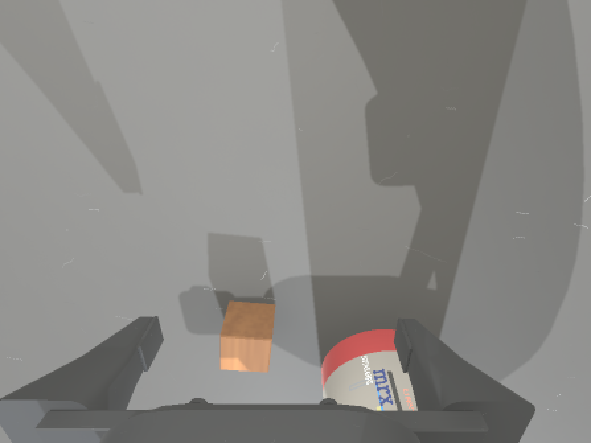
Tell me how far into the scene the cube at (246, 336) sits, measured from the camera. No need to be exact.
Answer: The depth is 15cm.
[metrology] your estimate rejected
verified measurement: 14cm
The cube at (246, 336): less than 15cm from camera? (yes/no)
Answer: Yes
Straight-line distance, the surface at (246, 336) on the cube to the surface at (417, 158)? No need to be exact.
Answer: It comes to 10cm.
